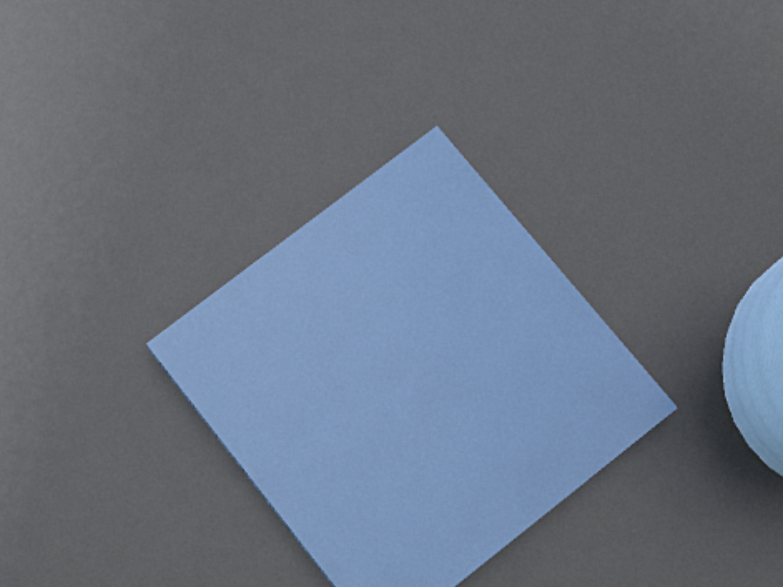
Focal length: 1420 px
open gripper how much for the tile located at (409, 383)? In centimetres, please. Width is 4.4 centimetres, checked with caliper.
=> 4.4 centimetres
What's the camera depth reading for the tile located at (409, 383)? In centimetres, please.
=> 16.6 centimetres
